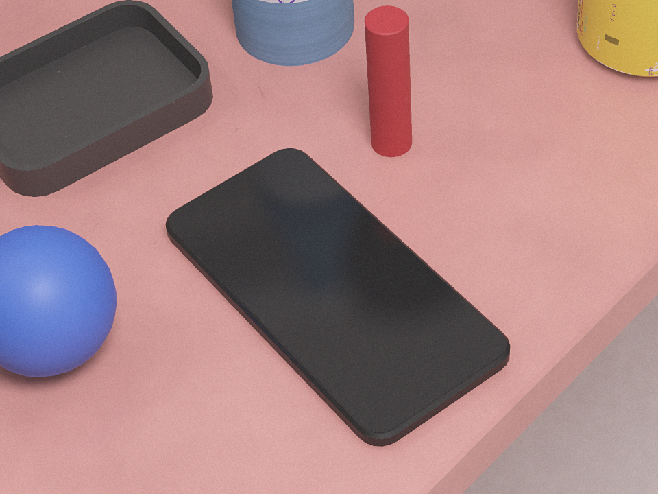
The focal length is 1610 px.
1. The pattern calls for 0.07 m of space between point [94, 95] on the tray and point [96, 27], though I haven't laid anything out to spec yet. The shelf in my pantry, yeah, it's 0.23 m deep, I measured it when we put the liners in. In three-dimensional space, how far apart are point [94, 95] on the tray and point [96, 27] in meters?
Approx. 0.042 m.
